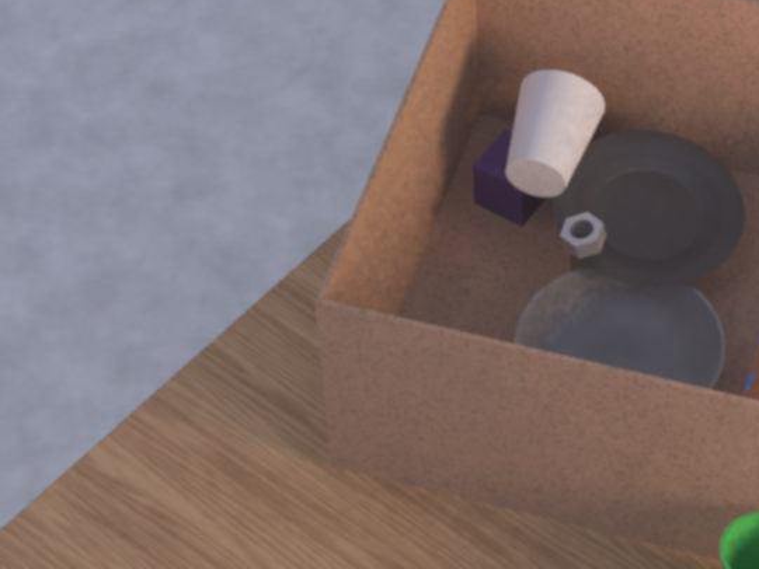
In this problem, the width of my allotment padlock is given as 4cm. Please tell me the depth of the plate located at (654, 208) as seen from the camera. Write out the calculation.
Actual size ~ 15.3 cm
Edges: (578, 163), (725, 258)
Size in pixels = sqrt((725 - 578)**2 + (258 - 163)**2) = 175 px
Focal length ~ 3060 px
Distance = focal length * actual size / size in pixels = 3060 * 15.3 / 175 = 267.5 cm
